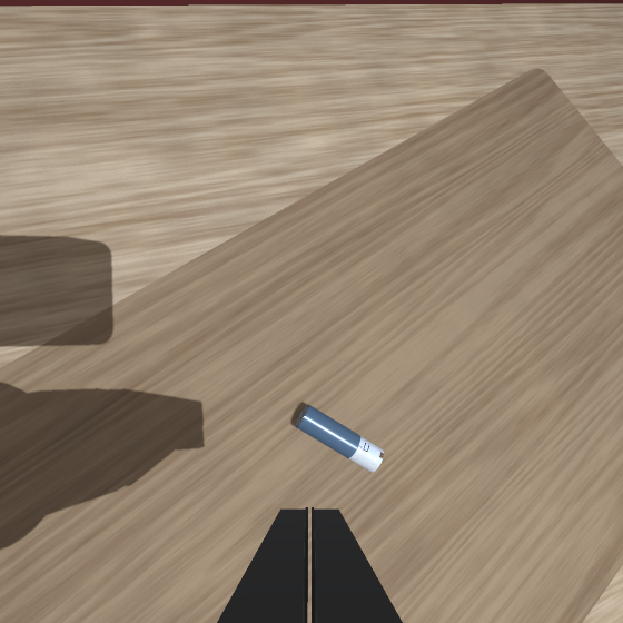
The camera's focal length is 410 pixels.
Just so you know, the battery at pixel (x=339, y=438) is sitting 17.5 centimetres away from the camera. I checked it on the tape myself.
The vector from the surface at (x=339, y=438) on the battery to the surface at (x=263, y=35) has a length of 22.2 centimetres.
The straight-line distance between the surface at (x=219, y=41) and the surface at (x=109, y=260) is 13.8 centimetres.
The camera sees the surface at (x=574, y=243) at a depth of 25 centimetres.
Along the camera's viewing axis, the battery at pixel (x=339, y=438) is 17.5 centimetres out.
